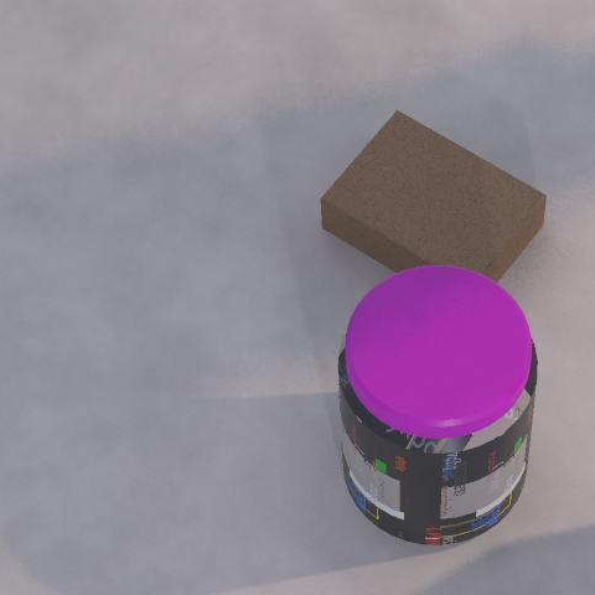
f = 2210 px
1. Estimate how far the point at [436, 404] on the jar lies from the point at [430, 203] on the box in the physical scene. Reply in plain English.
The vector from the point at [430, 203] on the box to the point at [436, 404] on the jar has a length of 18.9 centimeters.
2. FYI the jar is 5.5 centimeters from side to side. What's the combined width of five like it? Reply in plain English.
It works out to 27.5 centimeters.
